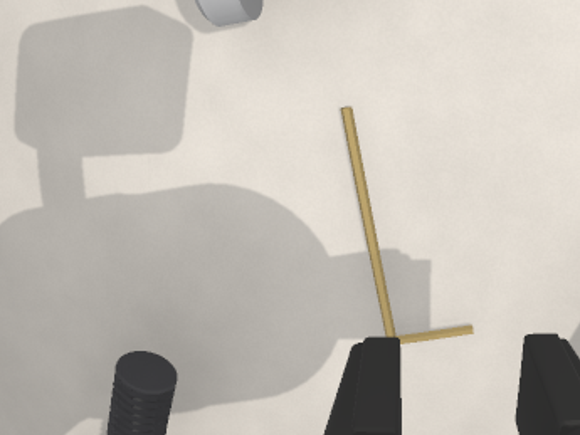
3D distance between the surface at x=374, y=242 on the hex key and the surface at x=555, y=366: 78 millimeters
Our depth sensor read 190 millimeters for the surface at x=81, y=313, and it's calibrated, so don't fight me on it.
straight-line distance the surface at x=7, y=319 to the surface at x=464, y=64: 191 millimeters
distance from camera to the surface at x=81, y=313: 190 millimeters
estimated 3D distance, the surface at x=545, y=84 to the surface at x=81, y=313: 171 millimeters
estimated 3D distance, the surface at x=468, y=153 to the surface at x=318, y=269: 56 millimeters
